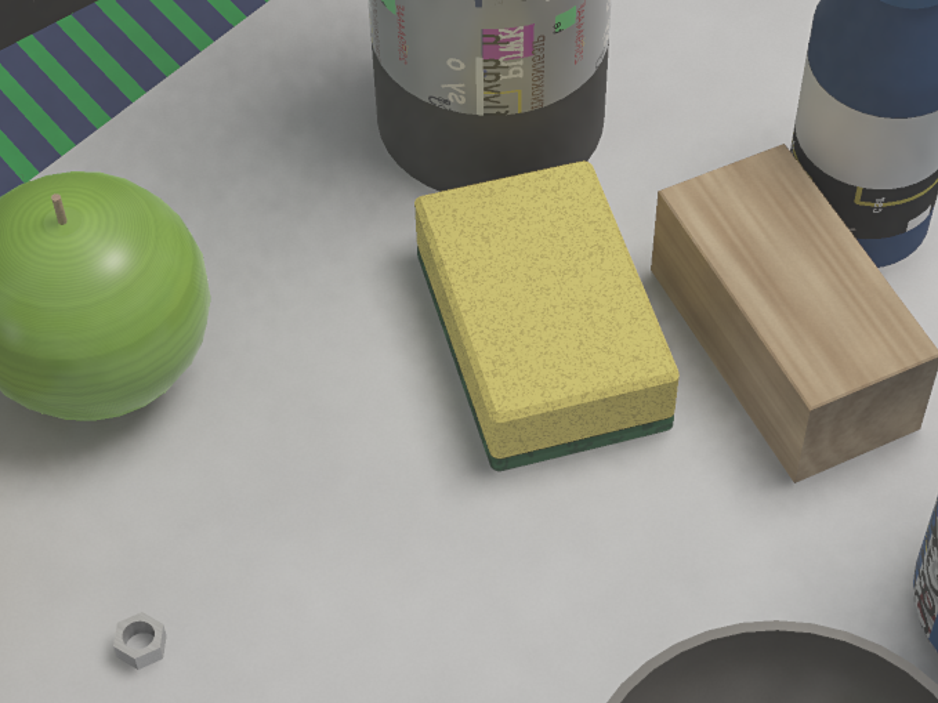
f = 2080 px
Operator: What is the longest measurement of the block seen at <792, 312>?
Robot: around 9.9cm
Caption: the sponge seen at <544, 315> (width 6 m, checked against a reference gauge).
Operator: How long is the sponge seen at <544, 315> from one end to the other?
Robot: around 9.1cm
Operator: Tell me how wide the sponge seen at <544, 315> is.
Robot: 6 m can't be right. It looks like about 6cm.
